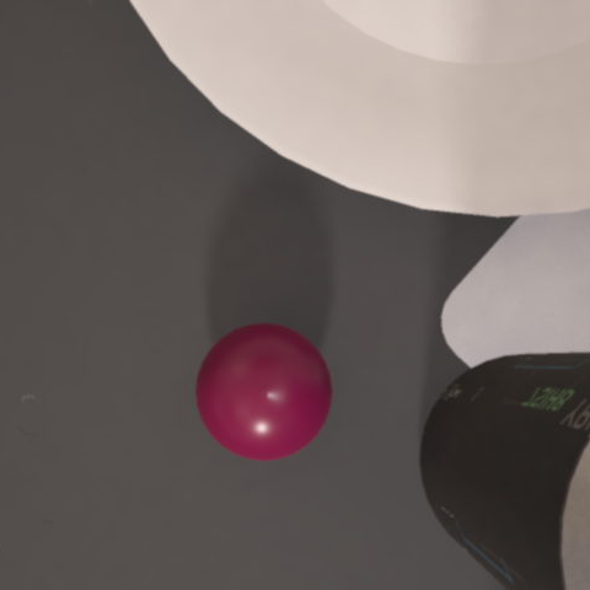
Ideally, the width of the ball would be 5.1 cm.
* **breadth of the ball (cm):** 3.8
